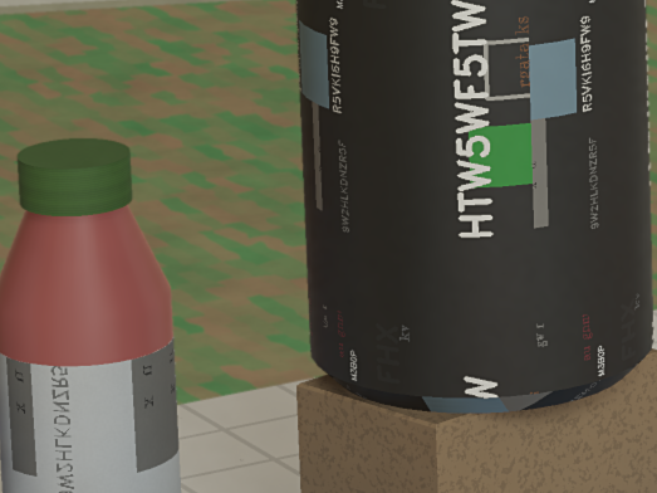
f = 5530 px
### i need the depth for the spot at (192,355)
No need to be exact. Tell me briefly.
3.9 m or so.

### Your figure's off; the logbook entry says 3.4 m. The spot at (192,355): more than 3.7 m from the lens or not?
No

